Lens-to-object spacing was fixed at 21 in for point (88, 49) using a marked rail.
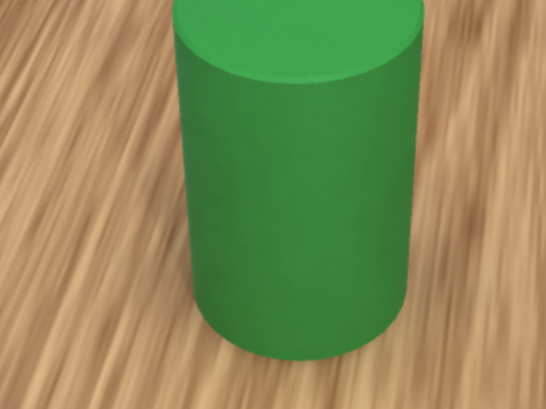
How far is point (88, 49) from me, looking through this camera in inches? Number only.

21

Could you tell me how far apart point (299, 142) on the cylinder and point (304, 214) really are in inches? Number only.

1

